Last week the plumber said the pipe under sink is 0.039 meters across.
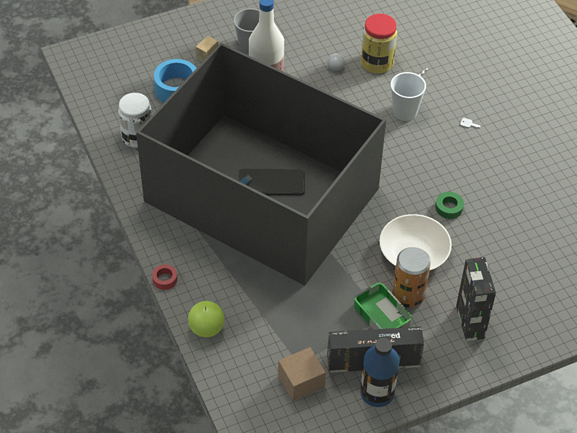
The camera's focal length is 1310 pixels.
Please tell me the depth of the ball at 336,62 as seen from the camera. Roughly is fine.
Roughly 3 meters from the viewpoint.

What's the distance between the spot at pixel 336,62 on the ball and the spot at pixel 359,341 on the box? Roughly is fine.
I'd say 0.8 meters.

